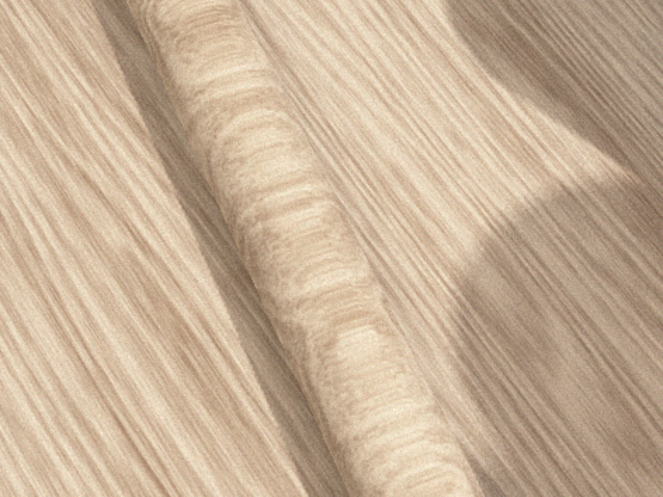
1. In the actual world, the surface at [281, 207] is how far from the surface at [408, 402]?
Roughly 0.05 m in a straight line.
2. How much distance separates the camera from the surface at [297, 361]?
That's 0.36 m.
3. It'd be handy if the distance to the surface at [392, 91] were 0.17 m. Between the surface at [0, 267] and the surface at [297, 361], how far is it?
approx 0.08 m
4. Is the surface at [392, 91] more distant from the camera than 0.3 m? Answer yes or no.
yes
